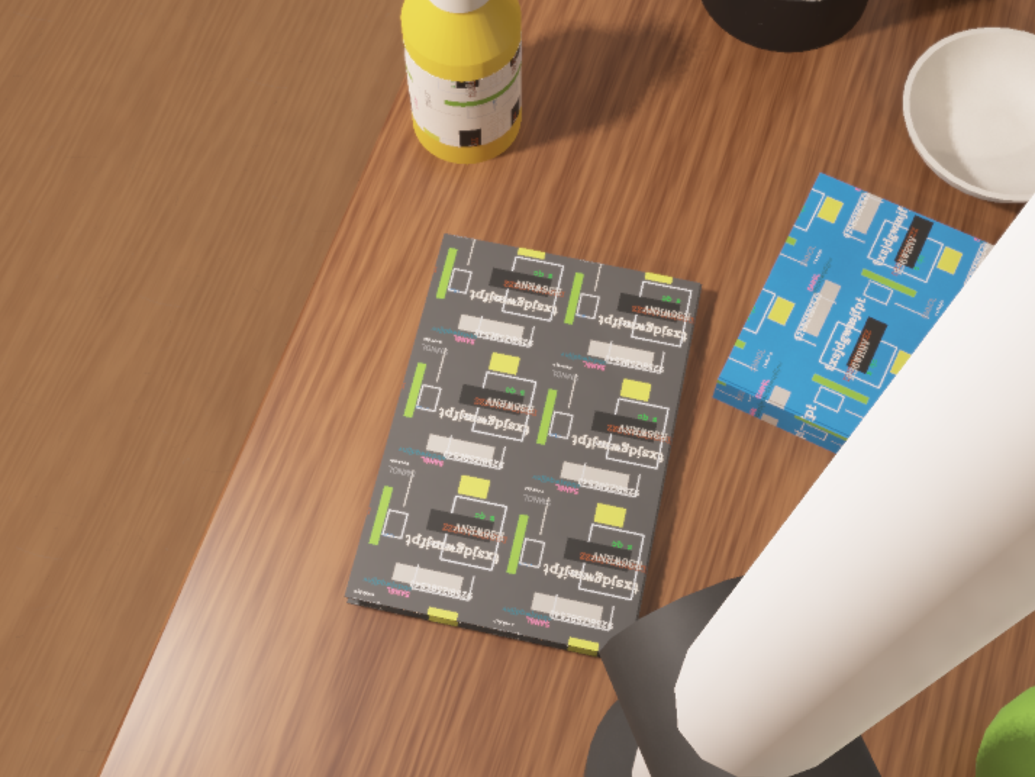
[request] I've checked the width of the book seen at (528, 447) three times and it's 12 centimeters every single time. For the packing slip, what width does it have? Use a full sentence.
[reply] In reality, the book seen at (528, 447) is 12 centimeters wide.
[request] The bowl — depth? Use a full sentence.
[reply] The depth of the bowl is 71 centimeters.
